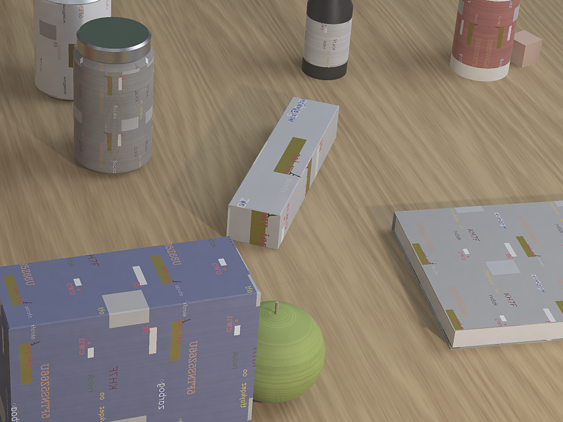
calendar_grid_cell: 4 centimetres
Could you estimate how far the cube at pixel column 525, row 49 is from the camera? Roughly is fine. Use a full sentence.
The z-distance from the camera to the cube at pixel column 525, row 49 is 159 centimetres.
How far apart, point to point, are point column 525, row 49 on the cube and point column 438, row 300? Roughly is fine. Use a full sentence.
The distance from point column 525, row 49 on the cube to point column 438, row 300 is 47 centimetres.
